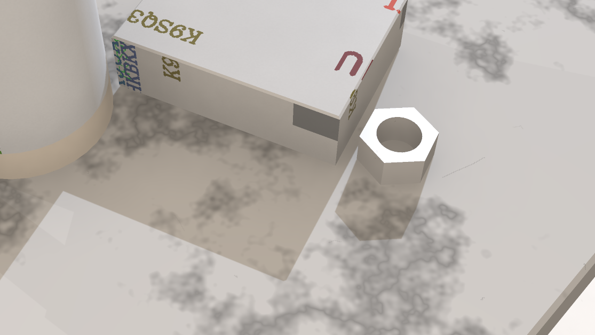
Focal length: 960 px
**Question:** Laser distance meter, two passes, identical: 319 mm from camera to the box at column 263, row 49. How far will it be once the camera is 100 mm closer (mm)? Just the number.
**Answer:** 219

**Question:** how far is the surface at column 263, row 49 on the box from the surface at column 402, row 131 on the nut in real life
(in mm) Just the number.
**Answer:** 54

